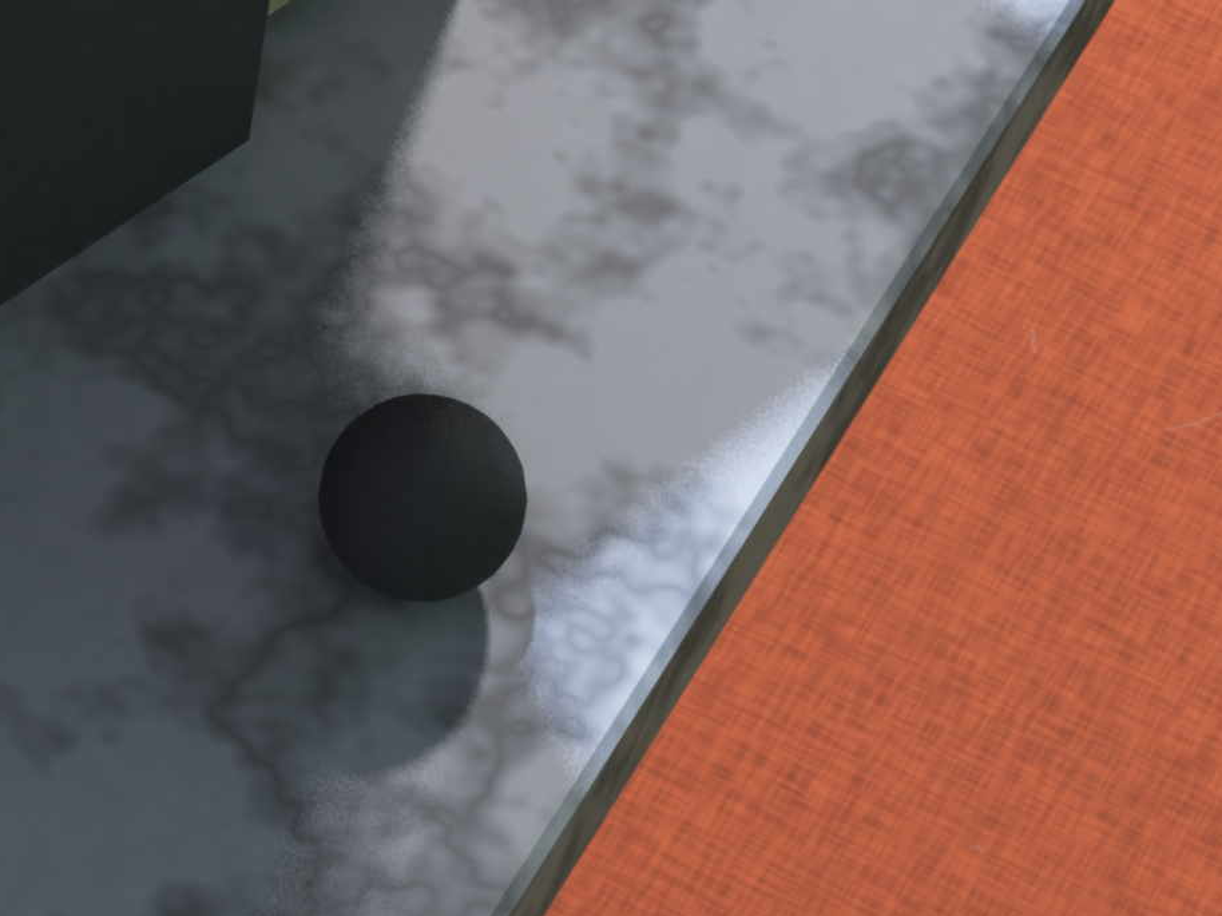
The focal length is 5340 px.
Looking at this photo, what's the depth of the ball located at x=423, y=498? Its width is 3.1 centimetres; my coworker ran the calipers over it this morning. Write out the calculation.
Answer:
Actual size: about 3.1 cm (as stated)
Edges: (318, 498), (526, 498)
Size in the image = 526 - 318 = 208 px
Depth = focal length * actual size / size in the image = 5340 * 3.1 / 208 = 79.6 cm
